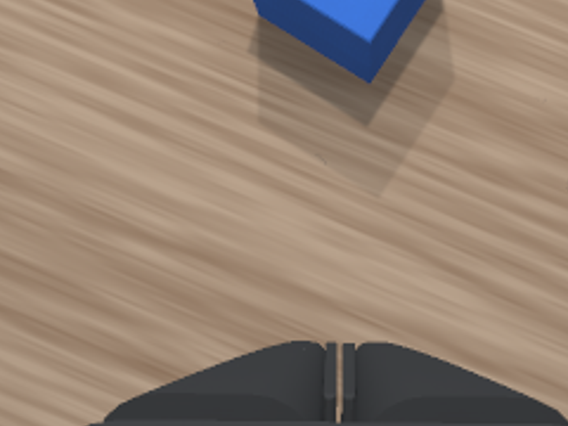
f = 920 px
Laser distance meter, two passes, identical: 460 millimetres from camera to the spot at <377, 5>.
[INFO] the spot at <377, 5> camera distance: 460 millimetres
